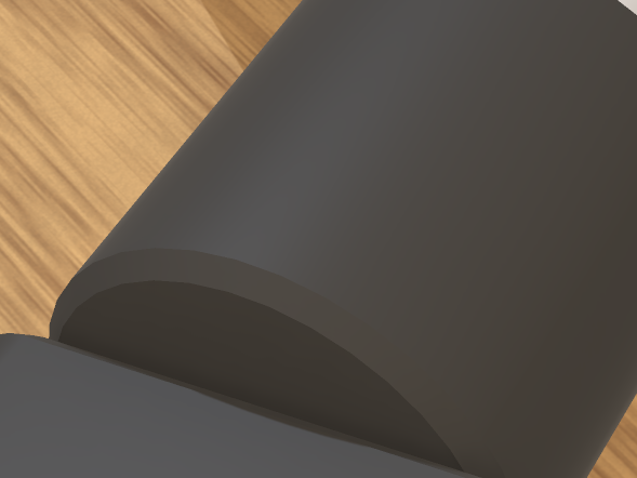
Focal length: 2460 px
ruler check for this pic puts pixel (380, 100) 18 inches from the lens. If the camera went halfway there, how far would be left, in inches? That would be 9 inches.
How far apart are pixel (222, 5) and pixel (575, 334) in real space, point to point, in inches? In the real scene, pixel (222, 5) and pixel (575, 334) are separated by 10.4 inches, point to point.
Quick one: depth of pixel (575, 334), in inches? In camera coordinates, pixel (575, 334) has a depth of 17.8 inches.
